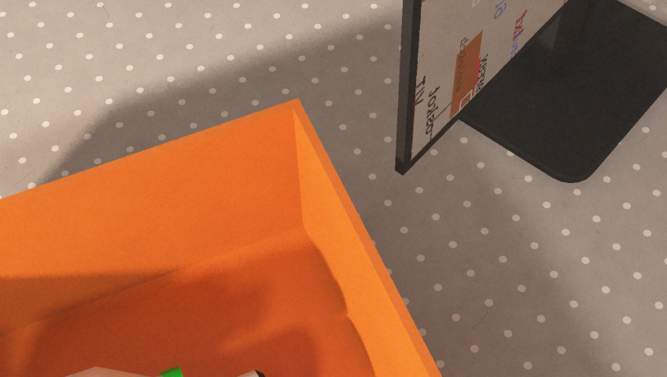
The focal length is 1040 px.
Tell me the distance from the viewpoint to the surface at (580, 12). ~966mm
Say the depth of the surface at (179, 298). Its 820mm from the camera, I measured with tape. 820mm
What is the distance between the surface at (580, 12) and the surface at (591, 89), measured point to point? ~70mm
